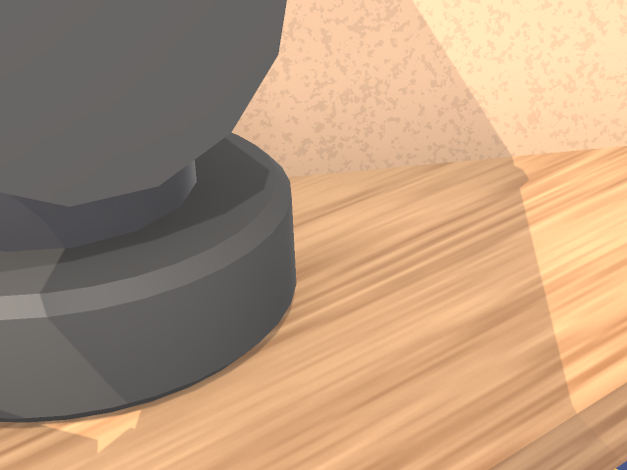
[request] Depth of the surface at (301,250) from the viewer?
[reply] About 34.7 cm.
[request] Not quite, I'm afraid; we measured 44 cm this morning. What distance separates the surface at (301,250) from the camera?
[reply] From what you told me, 44 cm.
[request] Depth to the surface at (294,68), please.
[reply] The camera is 48.4 cm from the surface at (294,68).
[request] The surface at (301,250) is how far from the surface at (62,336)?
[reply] It comes to 13.5 cm.
